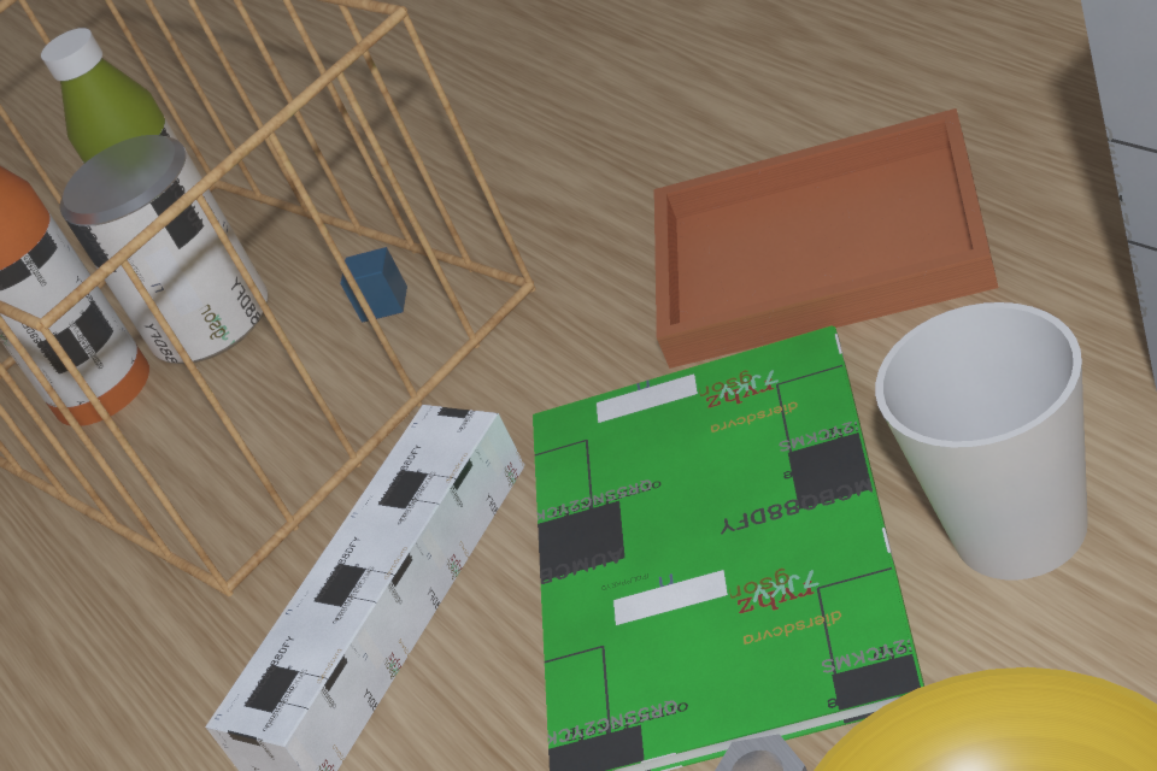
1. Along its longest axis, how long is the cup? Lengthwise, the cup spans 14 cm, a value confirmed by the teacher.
14 cm
